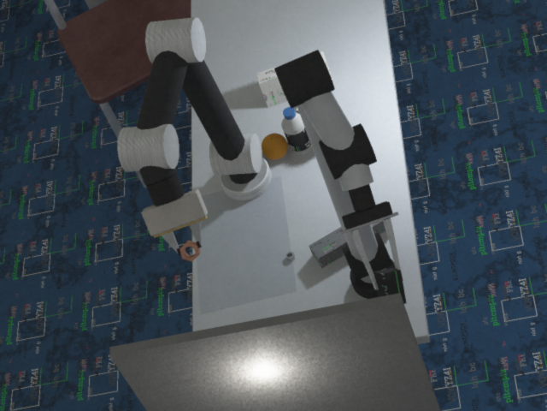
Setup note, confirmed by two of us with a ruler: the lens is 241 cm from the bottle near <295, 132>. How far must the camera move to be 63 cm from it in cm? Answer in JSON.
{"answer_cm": 178}
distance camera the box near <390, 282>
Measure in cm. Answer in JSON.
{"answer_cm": 190}
